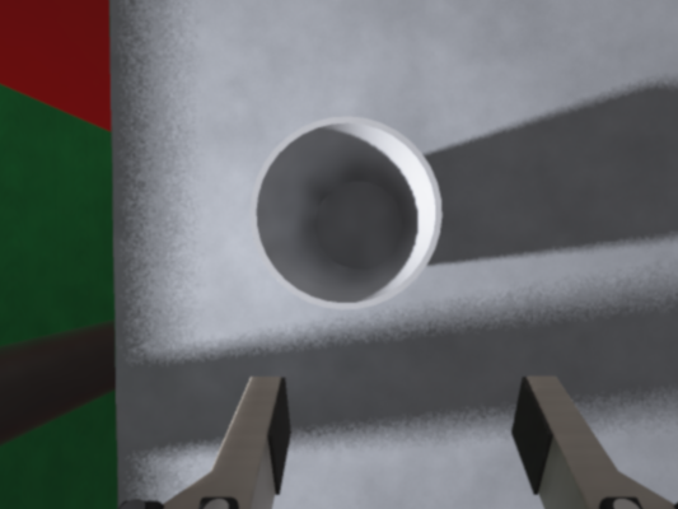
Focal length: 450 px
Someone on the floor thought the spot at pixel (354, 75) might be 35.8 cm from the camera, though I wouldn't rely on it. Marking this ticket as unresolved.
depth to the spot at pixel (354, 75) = 29.4 cm
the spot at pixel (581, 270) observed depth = 27.6 cm
